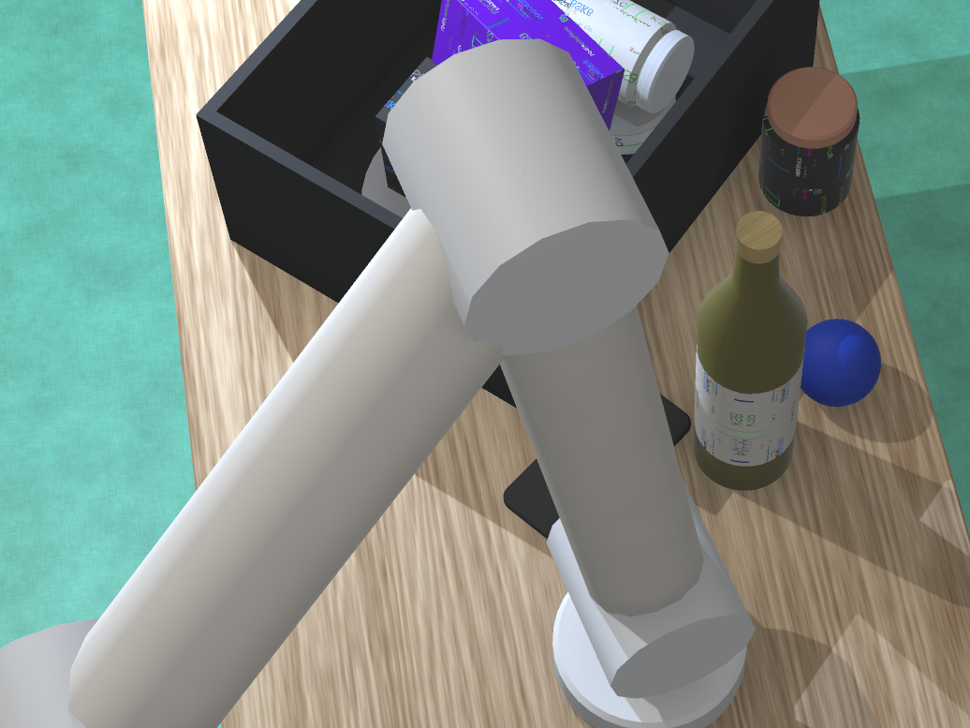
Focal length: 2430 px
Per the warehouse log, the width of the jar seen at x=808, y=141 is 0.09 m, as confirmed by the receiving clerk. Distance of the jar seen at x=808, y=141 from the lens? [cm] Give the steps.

True span = 9.0 cm (as stated)
Endpoints: (761, 136), (856, 147)
Span in the image = sqrt((856 - 761)^2 + (147 - 136)^2) = 96 px
Depth = focal length * true span / span in the image = 2430 * 9.0 / 96 = 227.8 cm
